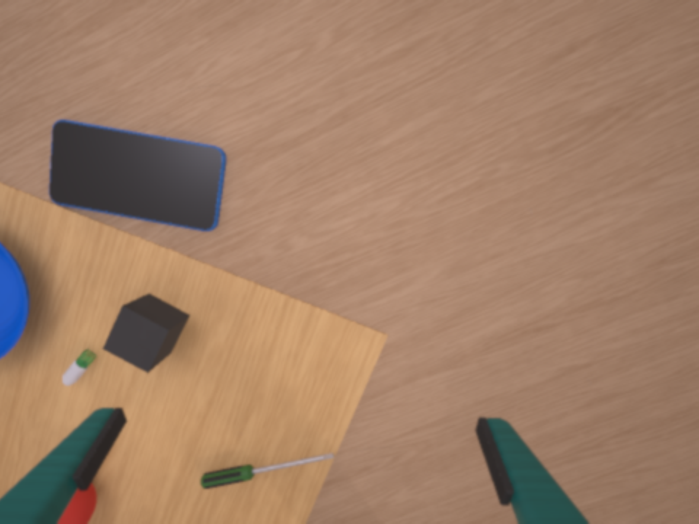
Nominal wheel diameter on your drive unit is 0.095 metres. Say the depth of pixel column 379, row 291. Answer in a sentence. Pixel column 379, row 291 sits 0.362 metres from the camera.
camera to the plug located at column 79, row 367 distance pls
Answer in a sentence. The distance from the camera to the plug located at column 79, row 367 is 0.359 metres.
